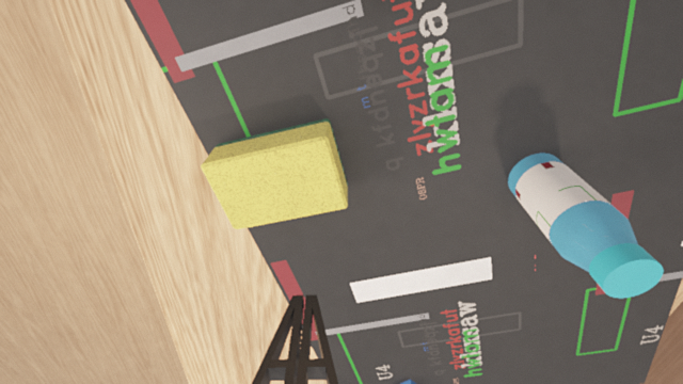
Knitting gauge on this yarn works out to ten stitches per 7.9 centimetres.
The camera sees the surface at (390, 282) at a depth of 35.4 centimetres.
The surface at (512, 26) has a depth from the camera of 22.3 centimetres.
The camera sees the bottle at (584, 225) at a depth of 20.5 centimetres.
